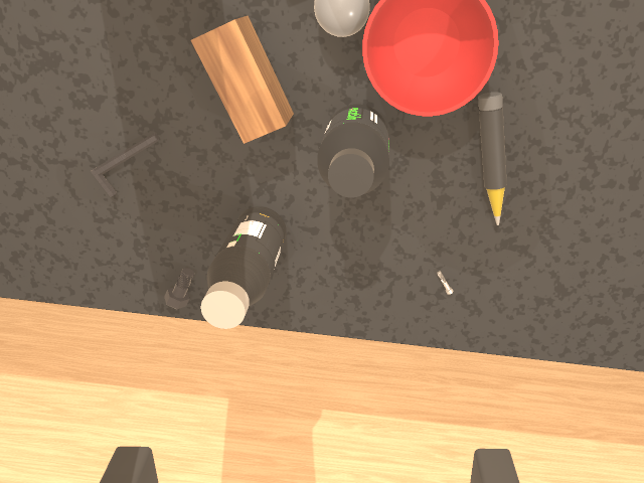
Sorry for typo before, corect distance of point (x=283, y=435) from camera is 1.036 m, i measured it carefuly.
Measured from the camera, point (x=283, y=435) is 1.036 m away.
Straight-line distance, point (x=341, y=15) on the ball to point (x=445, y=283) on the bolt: 0.297 m.
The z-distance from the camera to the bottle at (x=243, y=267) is 0.498 m.
